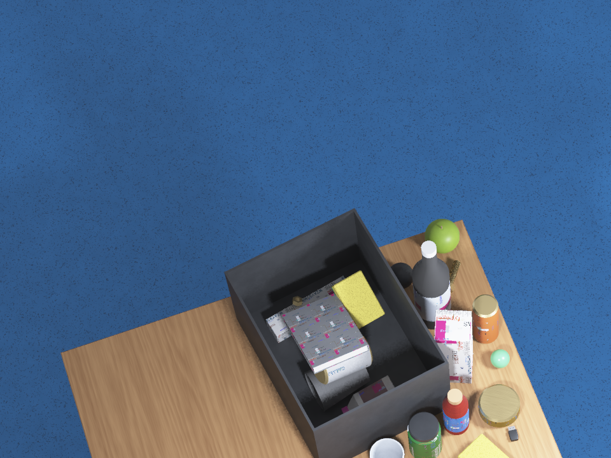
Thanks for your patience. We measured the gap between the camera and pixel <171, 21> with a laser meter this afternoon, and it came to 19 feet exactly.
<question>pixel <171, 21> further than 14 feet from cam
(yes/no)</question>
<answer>Yes.</answer>
